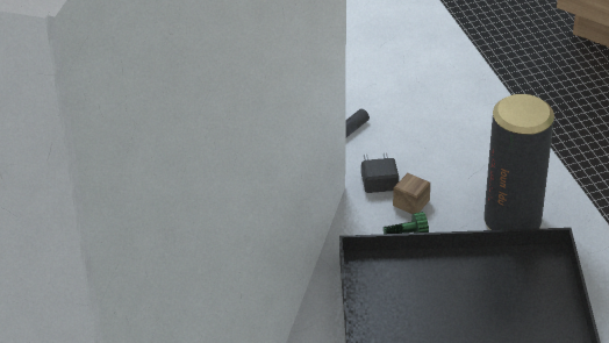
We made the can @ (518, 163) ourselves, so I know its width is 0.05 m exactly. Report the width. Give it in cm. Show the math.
Real size = 5.0 cm (as stated)
There's nothing to calculate: the width is 5.0 cm.
